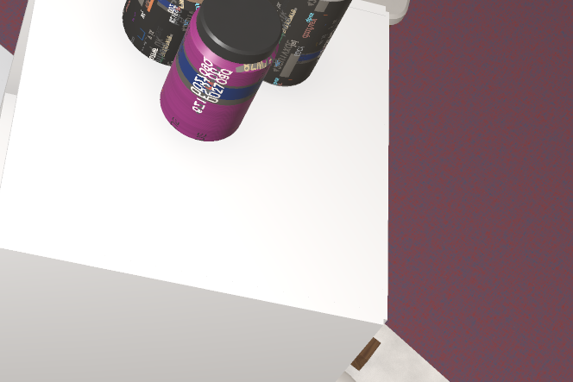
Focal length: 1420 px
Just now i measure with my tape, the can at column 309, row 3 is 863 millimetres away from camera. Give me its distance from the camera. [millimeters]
863 millimetres

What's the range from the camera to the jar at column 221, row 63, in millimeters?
825 millimetres

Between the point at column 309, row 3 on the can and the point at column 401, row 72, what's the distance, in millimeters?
1662 millimetres

